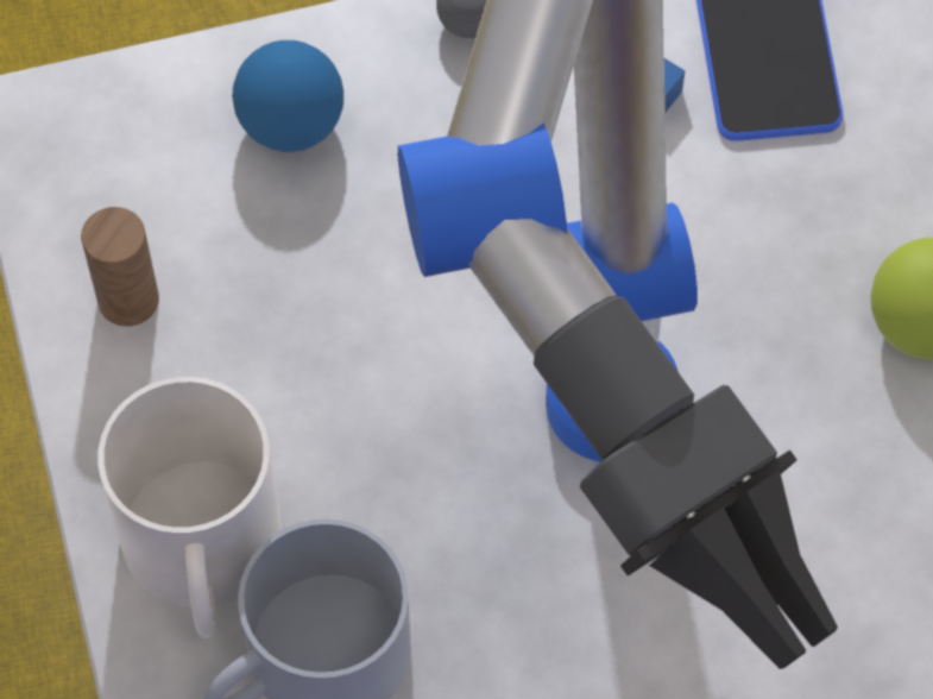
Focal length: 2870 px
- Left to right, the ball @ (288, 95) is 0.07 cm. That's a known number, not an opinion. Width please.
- Roughly 0.07 m. The 0.07 cm figure must have the wrong number or unit.
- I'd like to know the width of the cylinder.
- ~0.03 m
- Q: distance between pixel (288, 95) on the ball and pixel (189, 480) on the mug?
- ~0.23 m
